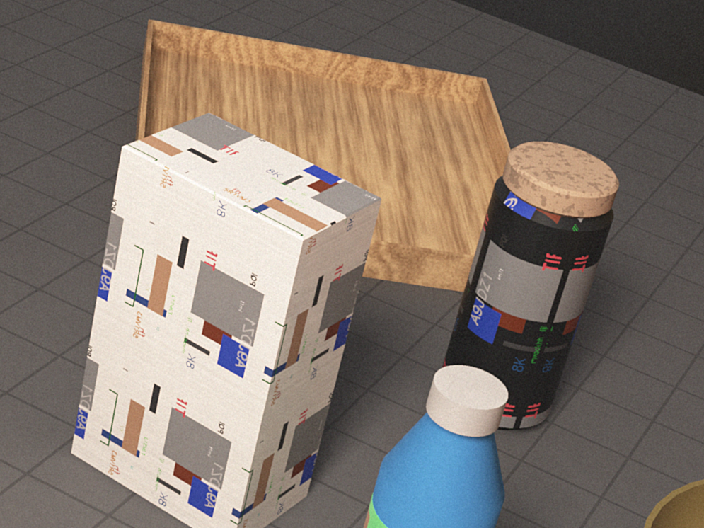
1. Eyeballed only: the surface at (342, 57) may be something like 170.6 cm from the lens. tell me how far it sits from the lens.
It's 127.8 cm away.
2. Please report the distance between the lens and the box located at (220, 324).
It's roughly 74.7 cm from the lens.
